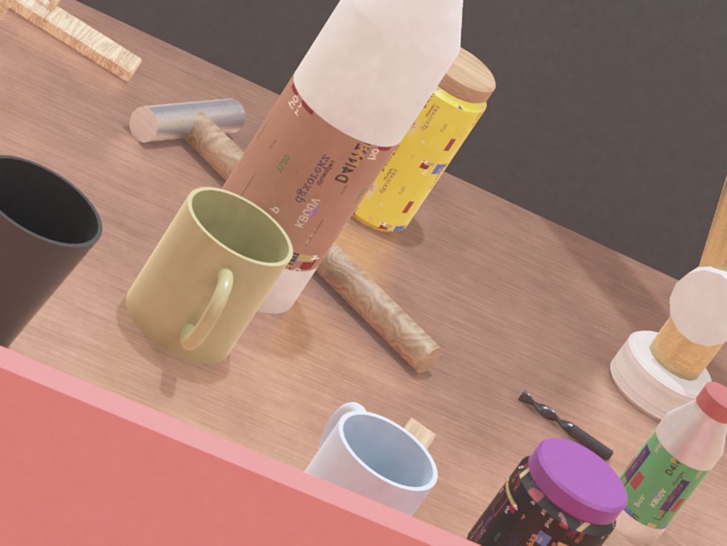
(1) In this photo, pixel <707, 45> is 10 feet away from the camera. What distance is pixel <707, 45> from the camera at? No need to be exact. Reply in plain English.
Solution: Measured from the camera, pixel <707, 45> is 10 feet away.
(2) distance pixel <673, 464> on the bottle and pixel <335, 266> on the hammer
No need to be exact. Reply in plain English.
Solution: Straight-line distance, pixel <673, 464> on the bottle to pixel <335, 266> on the hammer: 1 foot.
